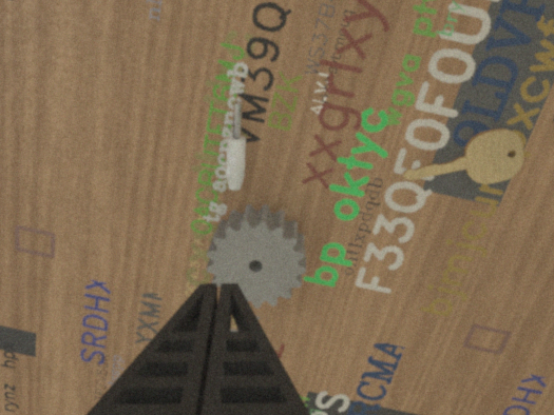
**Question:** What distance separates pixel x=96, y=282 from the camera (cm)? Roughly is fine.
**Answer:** 27 centimetres

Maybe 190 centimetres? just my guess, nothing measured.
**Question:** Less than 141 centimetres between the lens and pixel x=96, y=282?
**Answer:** yes

